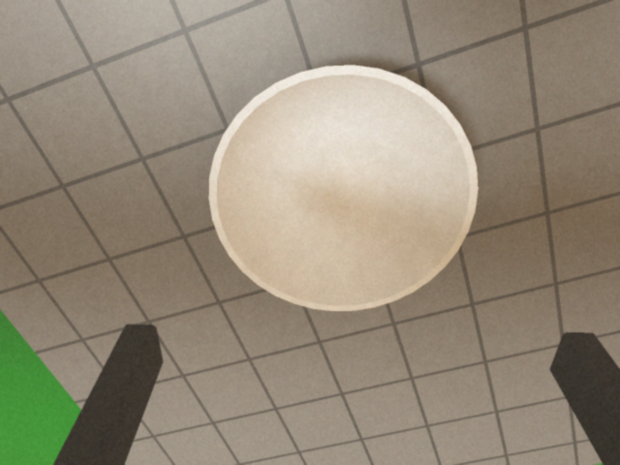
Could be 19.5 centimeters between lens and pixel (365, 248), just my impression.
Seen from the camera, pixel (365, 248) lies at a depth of 21.8 centimeters.
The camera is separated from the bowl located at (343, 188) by 20.8 centimeters.
